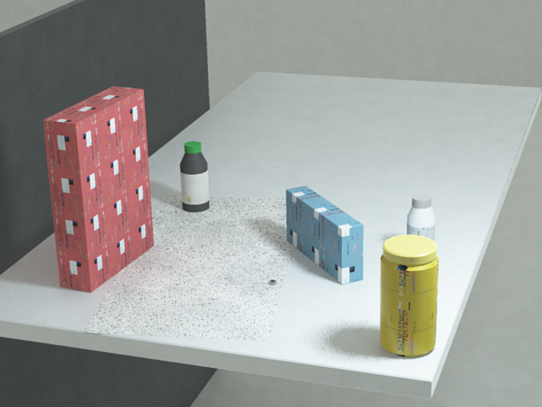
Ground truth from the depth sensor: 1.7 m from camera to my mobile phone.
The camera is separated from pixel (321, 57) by 5.06 m.
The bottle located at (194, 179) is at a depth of 1.99 m.
